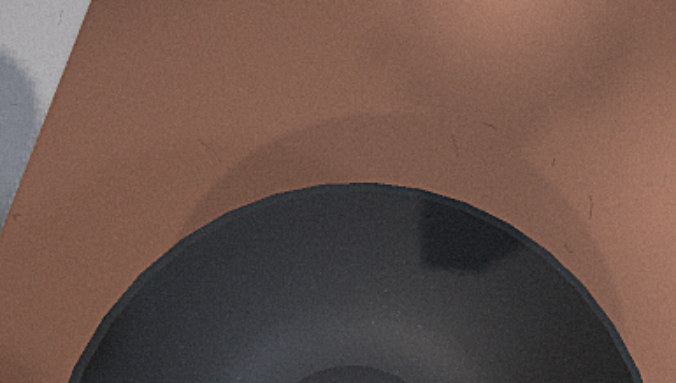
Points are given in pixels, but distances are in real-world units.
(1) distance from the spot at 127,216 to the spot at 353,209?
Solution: 0.099 m
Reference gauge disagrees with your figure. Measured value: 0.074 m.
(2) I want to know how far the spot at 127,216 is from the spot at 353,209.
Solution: 0.074 m
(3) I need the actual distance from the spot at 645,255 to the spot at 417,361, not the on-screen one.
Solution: 0.086 m
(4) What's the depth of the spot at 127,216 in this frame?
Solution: 0.194 m
